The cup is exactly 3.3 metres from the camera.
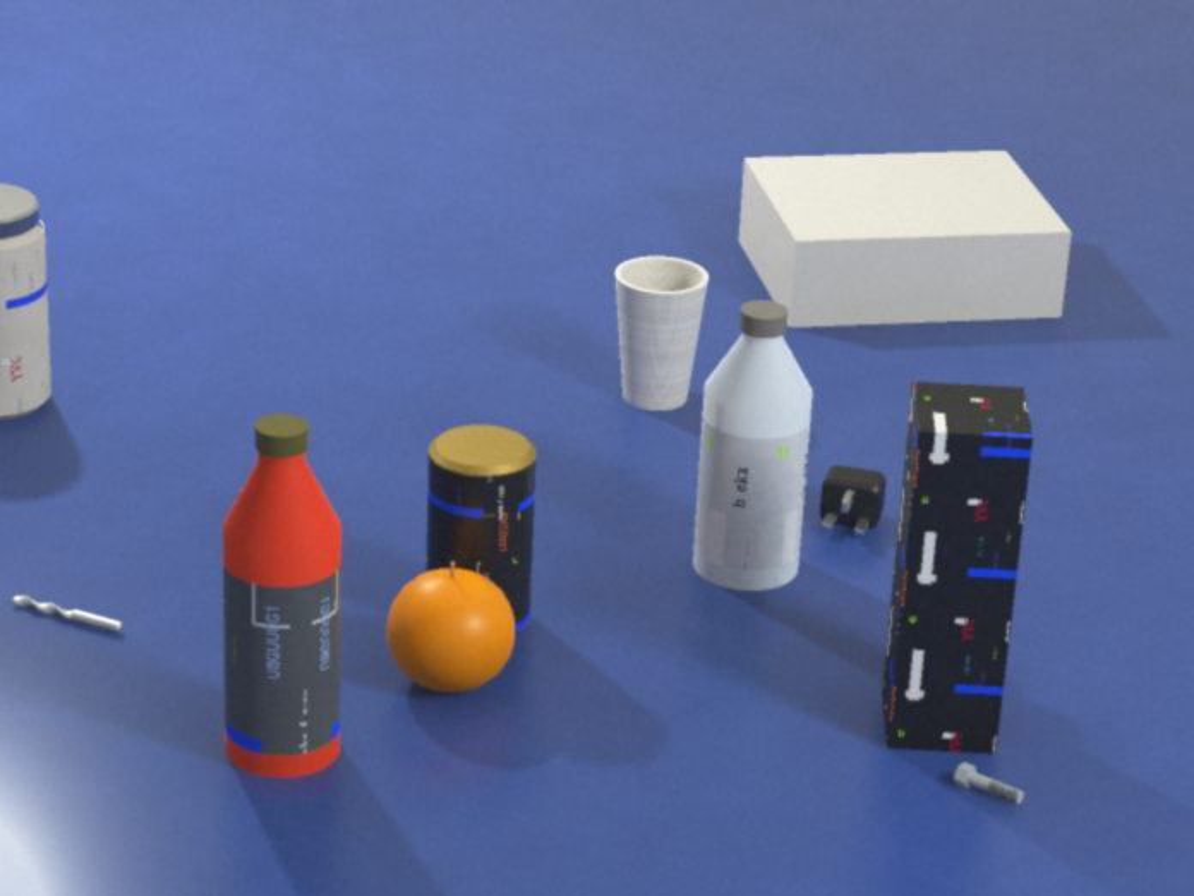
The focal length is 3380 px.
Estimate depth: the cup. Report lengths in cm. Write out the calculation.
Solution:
Depth = 330.0 cm (from the question)
Answer: 330.0 cm
